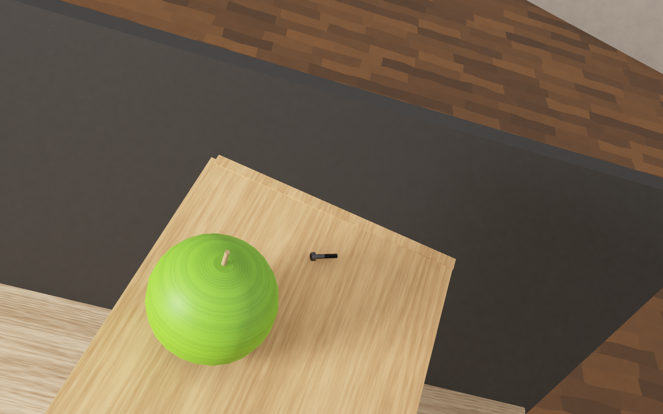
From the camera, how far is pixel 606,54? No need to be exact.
3.43 meters
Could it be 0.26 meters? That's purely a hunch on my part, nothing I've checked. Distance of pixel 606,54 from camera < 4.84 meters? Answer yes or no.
Yes
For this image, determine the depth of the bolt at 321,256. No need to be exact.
0.47 meters
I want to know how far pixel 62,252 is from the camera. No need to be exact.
0.99 meters
